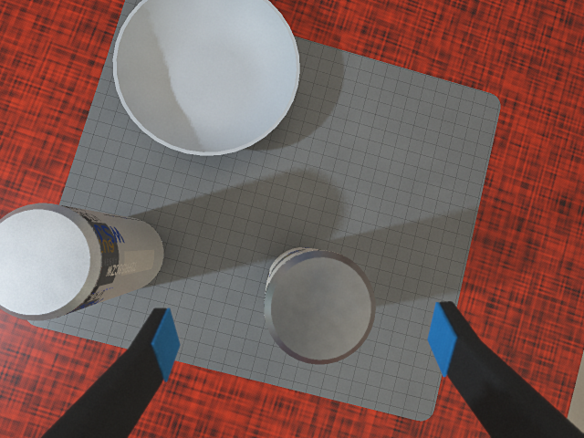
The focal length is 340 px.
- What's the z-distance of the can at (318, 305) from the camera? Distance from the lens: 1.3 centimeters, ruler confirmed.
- That 1.3 centimeters doesn't fit this picture. I'd estimate 19.6 centimeters.
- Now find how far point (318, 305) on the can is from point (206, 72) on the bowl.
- It's about 24.5 centimeters.
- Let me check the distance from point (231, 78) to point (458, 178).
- Around 23.9 centimeters, point to point.
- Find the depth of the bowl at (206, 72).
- It's about 32.1 centimeters away.
